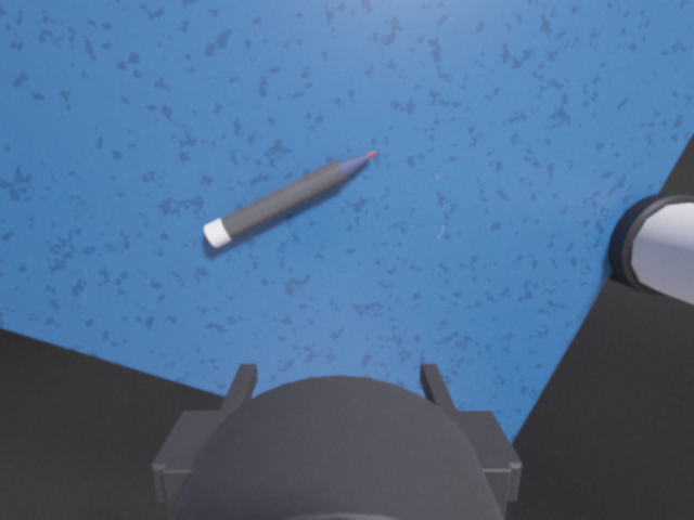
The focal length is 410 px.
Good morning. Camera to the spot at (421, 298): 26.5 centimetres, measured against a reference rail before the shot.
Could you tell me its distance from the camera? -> 26.5 centimetres
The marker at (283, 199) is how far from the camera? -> 22.6 centimetres
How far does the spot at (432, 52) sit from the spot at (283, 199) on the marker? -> 11.7 centimetres
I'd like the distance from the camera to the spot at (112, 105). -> 21.6 centimetres
